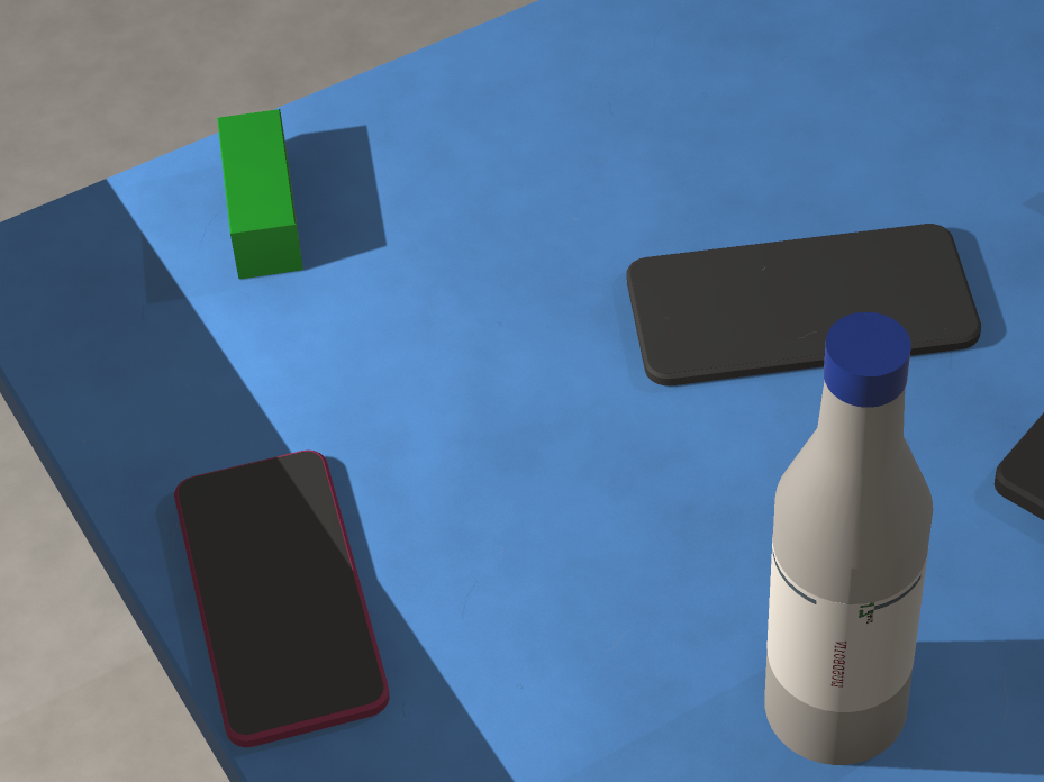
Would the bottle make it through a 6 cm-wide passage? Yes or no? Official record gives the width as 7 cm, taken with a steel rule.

No.

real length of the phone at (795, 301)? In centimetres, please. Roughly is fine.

Around 19 cm.

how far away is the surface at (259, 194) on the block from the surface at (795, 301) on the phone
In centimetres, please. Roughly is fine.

Around 31 cm.

